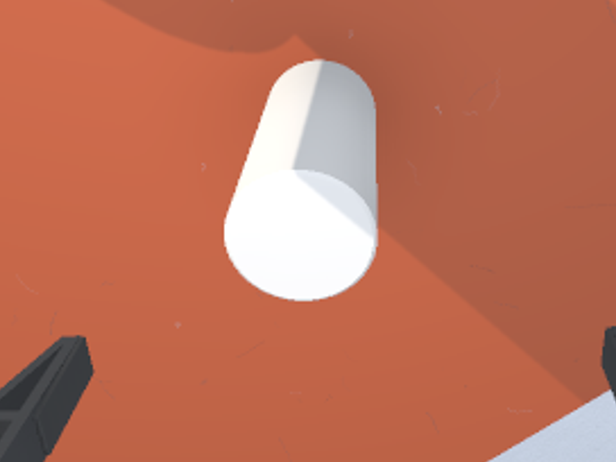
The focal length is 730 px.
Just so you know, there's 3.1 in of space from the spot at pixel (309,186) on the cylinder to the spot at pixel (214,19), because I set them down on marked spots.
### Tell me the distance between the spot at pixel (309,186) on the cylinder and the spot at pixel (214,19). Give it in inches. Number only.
3.1

